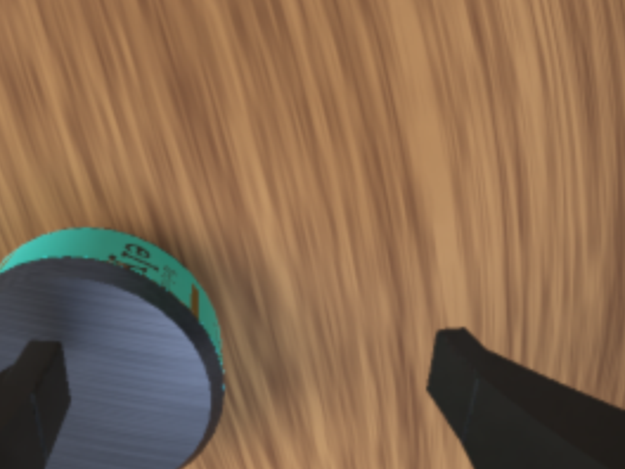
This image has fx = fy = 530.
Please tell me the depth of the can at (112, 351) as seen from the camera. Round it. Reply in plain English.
The camera is separated from the can at (112, 351) by 5 in.
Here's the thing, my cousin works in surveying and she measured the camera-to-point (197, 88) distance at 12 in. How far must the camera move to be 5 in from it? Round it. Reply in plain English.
It works out to 7 in.
